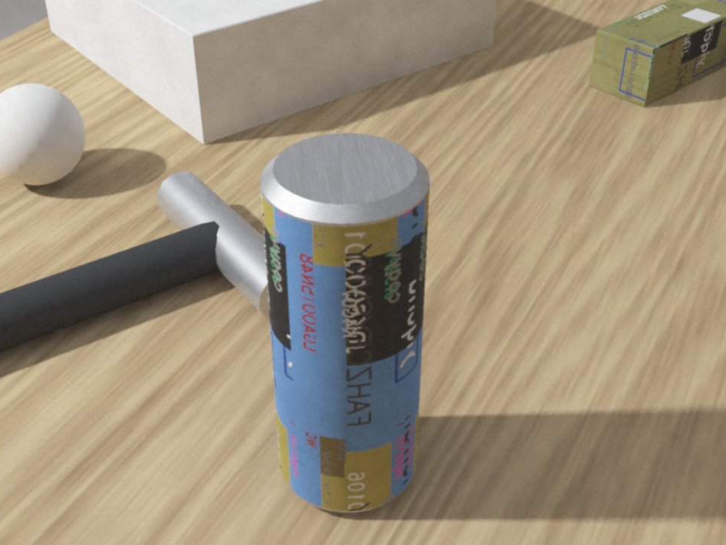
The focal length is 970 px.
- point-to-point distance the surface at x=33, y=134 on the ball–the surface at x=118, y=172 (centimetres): 6.1
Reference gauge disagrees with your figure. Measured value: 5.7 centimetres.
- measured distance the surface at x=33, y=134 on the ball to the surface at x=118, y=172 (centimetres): 5.7
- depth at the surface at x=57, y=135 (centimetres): 48.9
